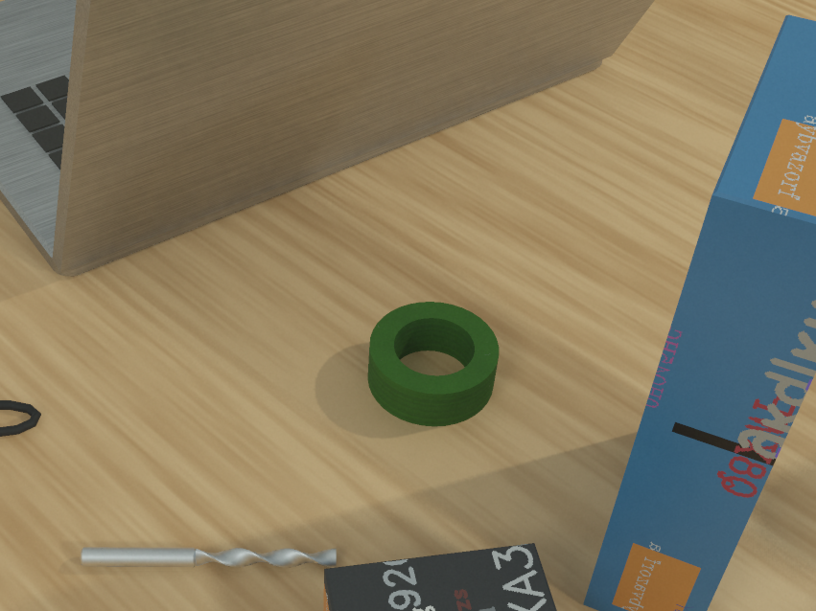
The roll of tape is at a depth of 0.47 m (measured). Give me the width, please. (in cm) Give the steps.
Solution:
Depth = 47.0 cm, as given
Opposite edges: (368, 360), (496, 367)
Span in pixels = sqrt((496 - 368)^2 + (367 - 360)^2) = 128 px
Focal length: about 1200 px
True span = depth * span in pixels / focal length = 47.0 * 128 / 1200 = 5.0 cm
